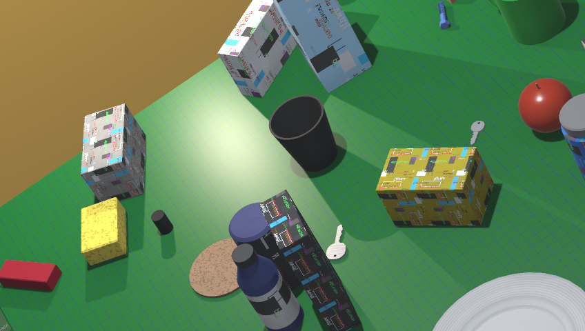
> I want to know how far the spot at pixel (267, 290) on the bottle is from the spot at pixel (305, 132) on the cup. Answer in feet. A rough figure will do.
1 ft
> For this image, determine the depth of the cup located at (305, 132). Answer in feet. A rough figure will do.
10 ft
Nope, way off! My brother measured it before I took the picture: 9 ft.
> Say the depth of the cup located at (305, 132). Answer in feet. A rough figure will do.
9 ft
